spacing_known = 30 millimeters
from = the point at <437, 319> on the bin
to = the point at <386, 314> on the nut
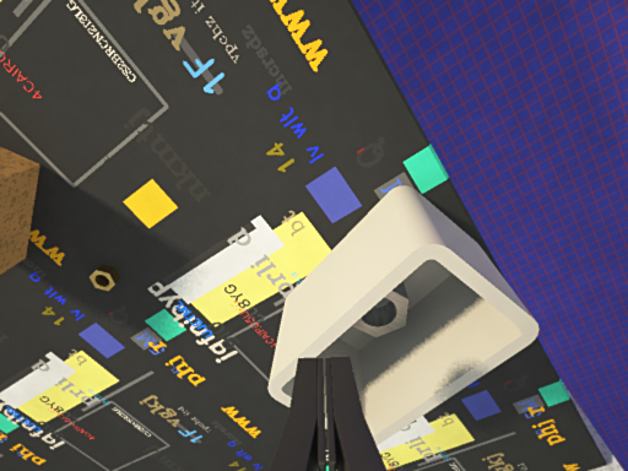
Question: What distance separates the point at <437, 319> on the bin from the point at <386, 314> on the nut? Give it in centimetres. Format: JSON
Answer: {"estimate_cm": 3}

